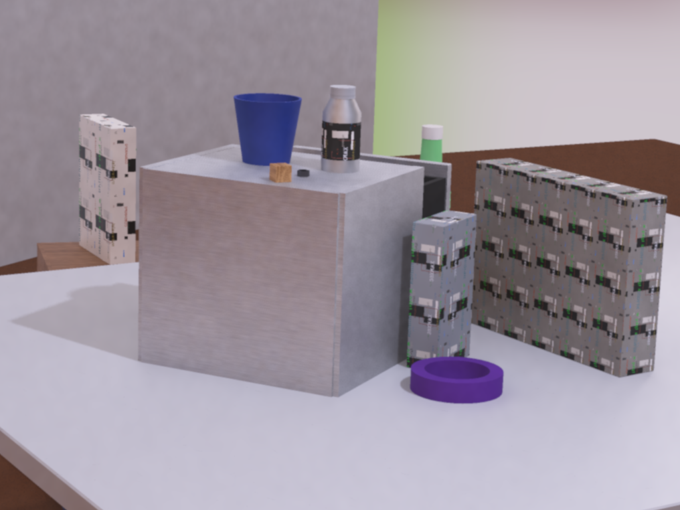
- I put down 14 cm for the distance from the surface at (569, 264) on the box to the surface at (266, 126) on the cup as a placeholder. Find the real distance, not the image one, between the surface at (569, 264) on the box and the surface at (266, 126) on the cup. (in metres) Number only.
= 0.41
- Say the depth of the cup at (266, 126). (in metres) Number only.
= 2.03
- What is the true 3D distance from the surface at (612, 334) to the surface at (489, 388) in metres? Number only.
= 0.2
